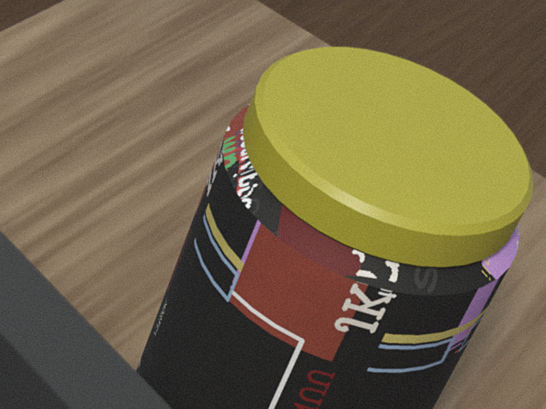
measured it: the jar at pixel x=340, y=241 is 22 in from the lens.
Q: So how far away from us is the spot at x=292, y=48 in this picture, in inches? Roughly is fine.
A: 40 in
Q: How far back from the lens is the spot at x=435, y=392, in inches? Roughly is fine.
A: 24 in
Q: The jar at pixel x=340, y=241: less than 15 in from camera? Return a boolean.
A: false
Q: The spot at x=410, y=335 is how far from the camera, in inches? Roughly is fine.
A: 23 in
